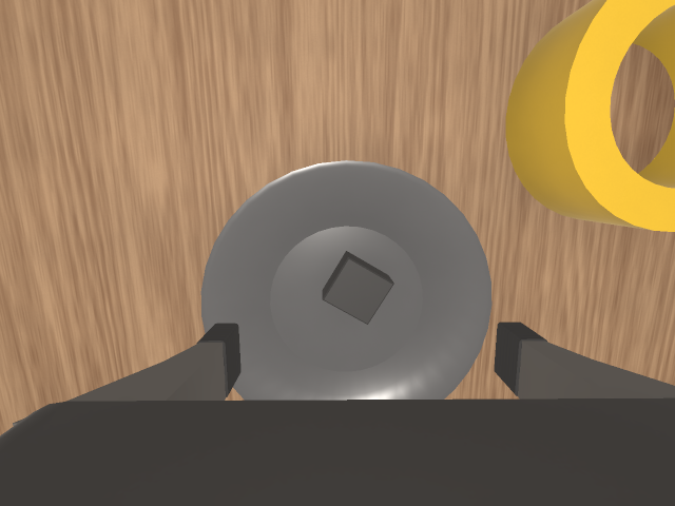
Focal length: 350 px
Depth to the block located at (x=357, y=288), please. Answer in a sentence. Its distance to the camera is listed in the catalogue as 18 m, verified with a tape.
About 18.3 centimetres, going by the photo. Is 18 m a typo?
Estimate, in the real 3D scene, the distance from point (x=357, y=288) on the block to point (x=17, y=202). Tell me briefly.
Straight line: 19 centimetres.
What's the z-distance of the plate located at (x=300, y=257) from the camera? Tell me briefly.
Around 19.7 centimetres.
